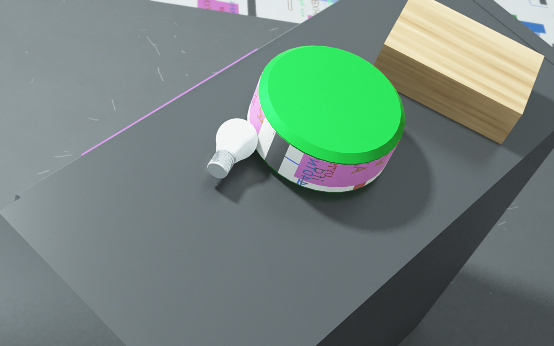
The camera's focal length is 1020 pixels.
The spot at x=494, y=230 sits 1025 mm from the camera.
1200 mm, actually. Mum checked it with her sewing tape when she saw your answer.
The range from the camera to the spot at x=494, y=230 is 1200 mm.
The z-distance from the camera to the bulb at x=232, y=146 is 635 mm.
